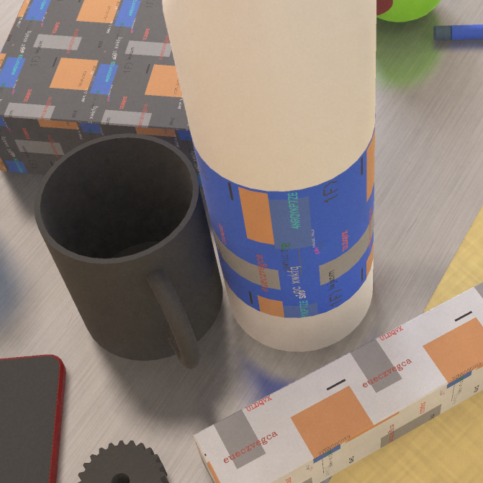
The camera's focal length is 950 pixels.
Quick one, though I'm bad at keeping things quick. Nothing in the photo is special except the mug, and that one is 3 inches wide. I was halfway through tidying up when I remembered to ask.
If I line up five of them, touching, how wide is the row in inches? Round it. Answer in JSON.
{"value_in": 15}
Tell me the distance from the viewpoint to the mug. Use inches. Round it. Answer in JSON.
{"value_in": 21}
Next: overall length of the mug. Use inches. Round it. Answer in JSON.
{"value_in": 5}
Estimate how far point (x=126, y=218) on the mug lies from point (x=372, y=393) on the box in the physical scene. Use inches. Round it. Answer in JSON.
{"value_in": 7}
